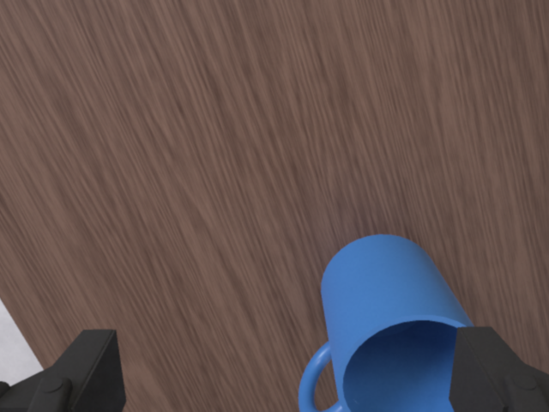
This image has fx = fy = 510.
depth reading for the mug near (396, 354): 33 cm.
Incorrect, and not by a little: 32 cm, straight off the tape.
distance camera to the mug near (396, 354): 32 cm.
